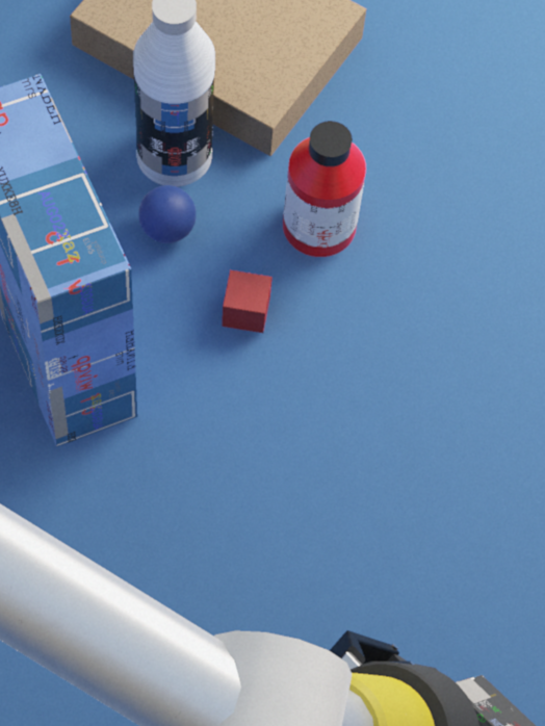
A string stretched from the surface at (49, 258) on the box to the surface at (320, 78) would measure 38.2 cm.
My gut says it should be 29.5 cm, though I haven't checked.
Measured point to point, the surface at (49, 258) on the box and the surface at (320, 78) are 38.2 cm apart.
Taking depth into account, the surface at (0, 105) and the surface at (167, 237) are 21.8 cm apart.
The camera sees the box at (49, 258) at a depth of 114.2 cm.
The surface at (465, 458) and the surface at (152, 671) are 56.3 cm apart.
